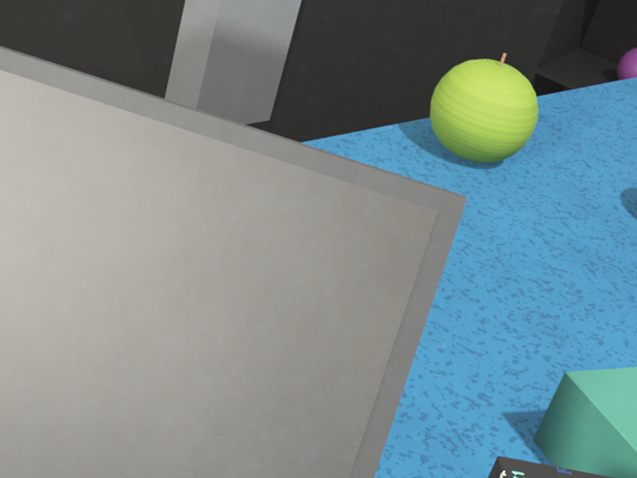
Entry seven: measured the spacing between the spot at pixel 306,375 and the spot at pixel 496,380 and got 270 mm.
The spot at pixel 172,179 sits 479 mm from the camera.
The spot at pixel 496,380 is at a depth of 716 mm.
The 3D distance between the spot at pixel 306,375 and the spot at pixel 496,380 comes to 270 mm.
